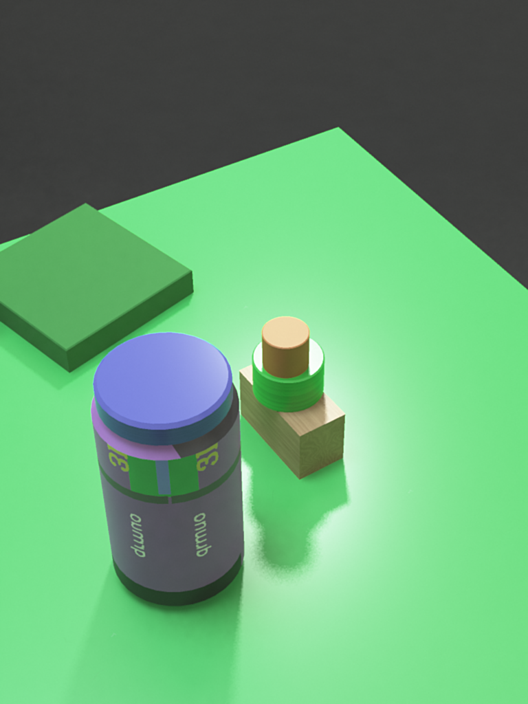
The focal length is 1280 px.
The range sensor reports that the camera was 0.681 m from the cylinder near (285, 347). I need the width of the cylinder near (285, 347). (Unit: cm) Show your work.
Distance = 68.1 cm (as stated)
Edge pixels: (262, 347), (309, 347)
Size in the image = 309 - 262 = 47 px
Physical size = distance * size in the image / focal length = 68.1 * 47 / 1280 = 2.5 cm
